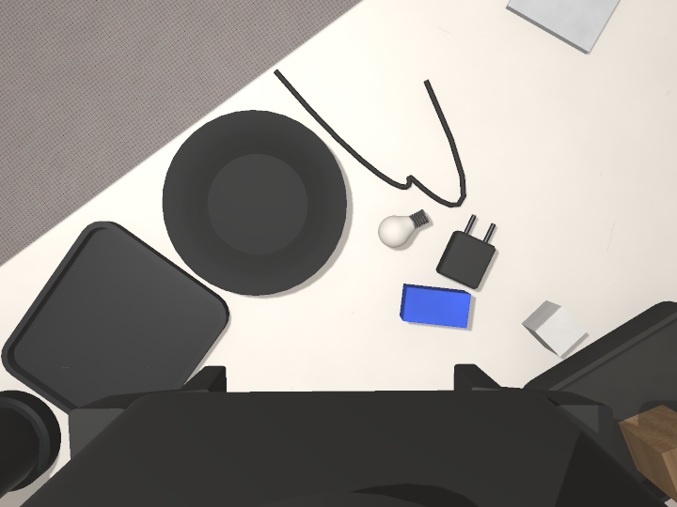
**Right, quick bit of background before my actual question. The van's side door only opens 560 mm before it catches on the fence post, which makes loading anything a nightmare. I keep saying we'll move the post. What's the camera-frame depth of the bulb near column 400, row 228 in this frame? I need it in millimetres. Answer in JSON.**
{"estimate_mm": 404}

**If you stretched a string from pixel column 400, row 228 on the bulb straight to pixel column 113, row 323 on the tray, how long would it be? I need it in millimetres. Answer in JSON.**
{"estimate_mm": 277}

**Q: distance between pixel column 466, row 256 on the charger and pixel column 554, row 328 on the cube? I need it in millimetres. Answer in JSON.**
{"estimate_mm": 96}

